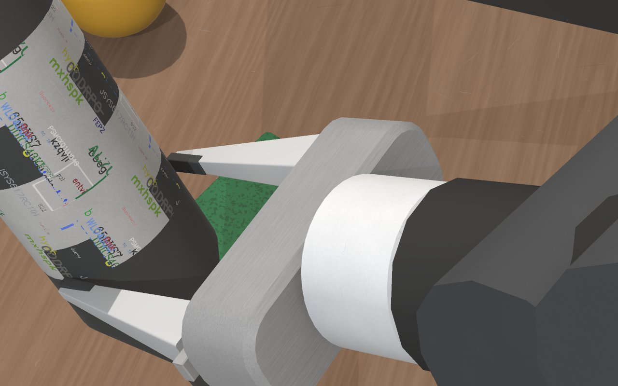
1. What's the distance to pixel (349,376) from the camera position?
80.8 cm.
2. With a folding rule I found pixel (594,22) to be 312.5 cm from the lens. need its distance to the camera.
312.5 cm.
